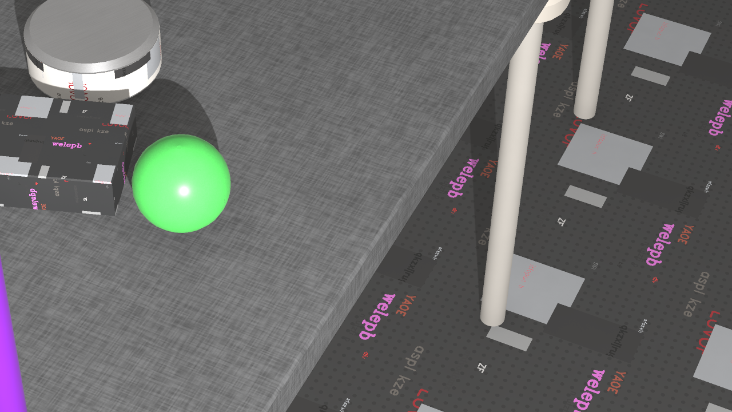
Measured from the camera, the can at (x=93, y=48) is 105.8cm away.
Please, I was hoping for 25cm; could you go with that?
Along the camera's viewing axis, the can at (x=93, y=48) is 105.8cm out.
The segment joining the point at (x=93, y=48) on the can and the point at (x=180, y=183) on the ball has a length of 14.7cm.
